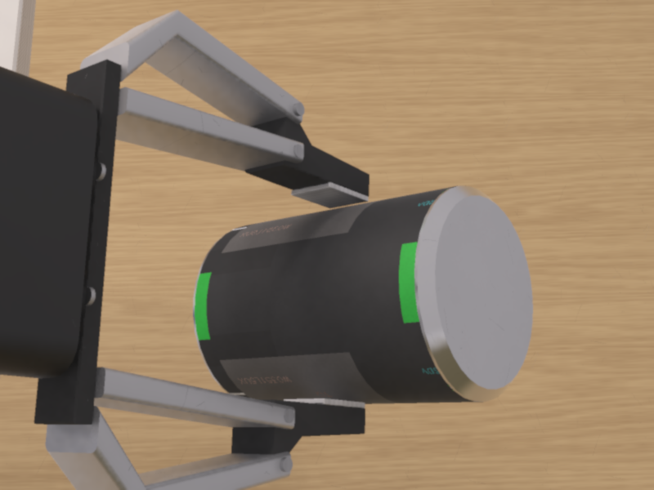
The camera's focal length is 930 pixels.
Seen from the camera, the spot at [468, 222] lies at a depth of 310 millimetres.
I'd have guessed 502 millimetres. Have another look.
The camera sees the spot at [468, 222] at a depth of 310 millimetres.
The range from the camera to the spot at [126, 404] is 253 millimetres.
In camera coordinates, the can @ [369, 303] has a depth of 300 millimetres.
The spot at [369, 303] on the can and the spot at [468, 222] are 44 millimetres apart.
